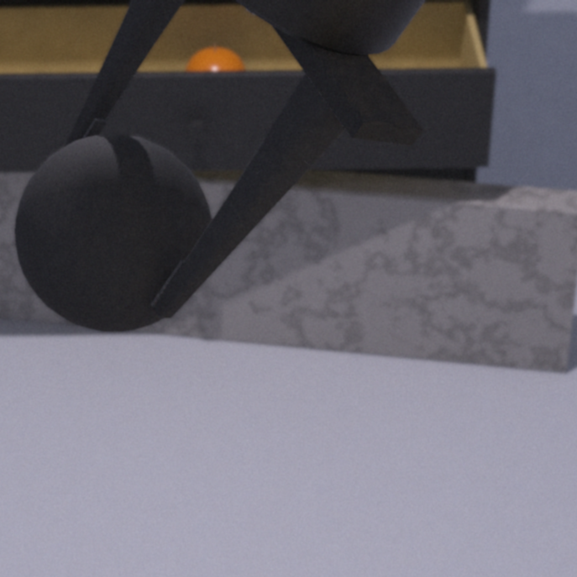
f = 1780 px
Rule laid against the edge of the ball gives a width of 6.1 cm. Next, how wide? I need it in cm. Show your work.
True span ≈ 6.1 cm (your figure)
So the width is 6.1 cm.
